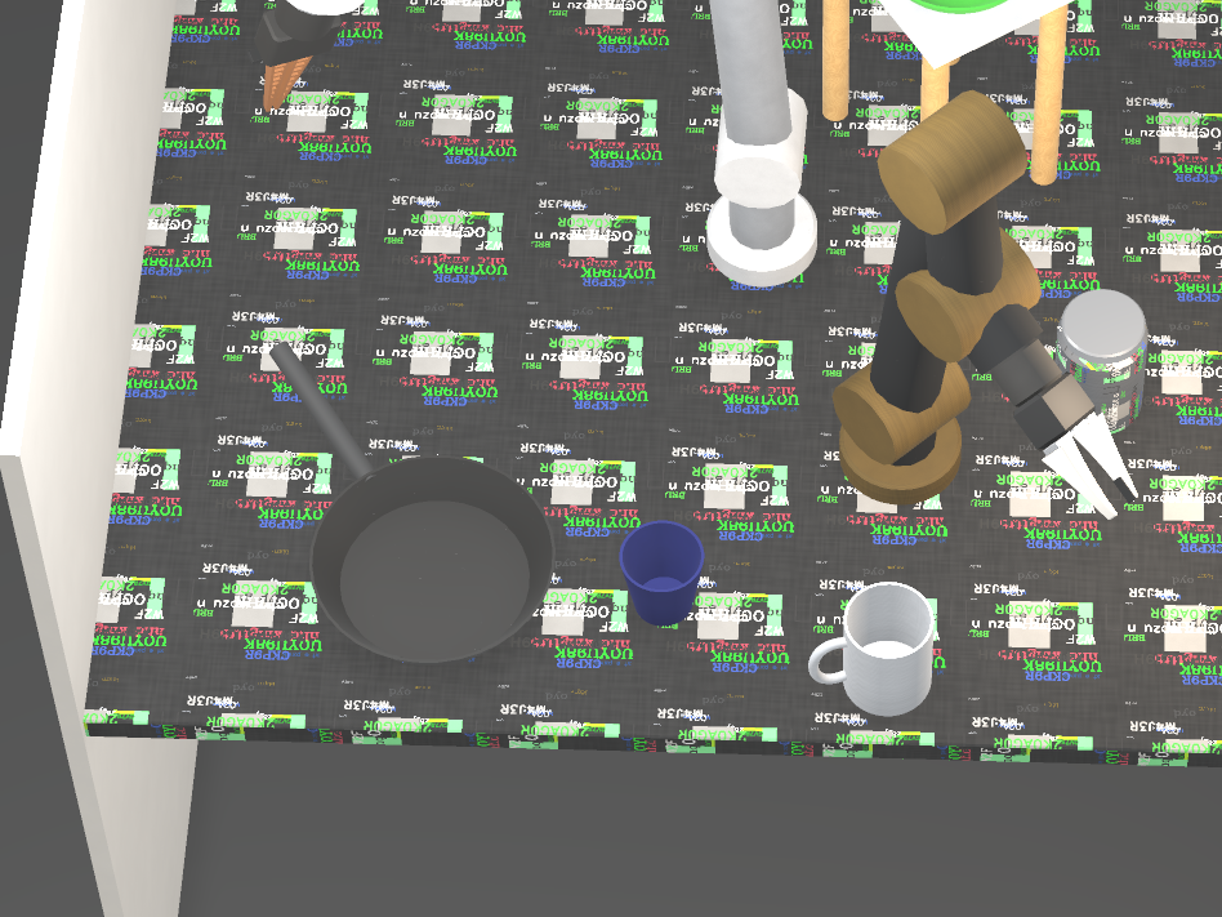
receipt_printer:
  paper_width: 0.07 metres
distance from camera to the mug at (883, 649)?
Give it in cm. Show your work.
Real size ≈ 10.1 cm
Edges: (843, 621), (931, 676)
Size in the image = √((931 - 843)² + (676 - 621)²) = 104 px
Focal length ≈ 5120 px
Distance = focal length · real size / size in the image = 5120 · 10.1 / 104 = 497.2 cm
